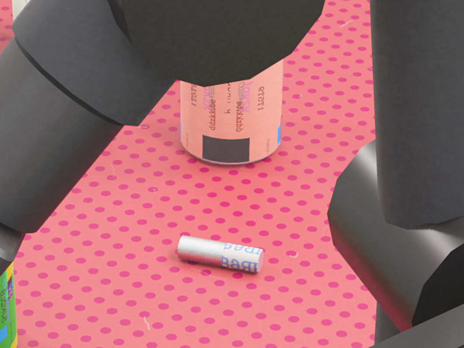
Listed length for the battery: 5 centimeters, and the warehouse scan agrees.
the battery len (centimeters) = 5
